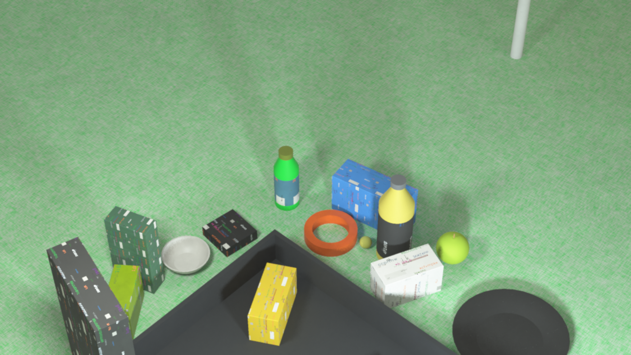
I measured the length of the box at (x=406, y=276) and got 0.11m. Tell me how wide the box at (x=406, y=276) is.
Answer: 0.07m.
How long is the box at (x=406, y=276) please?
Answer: 0.11m.
